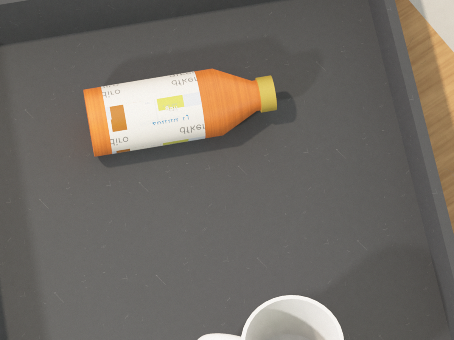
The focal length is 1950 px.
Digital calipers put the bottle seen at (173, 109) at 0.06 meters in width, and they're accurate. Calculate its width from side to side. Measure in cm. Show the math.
Actual size ≈ 6.0 cm (as stated)
There's nothing to calculate: the width is 6.0 cm.
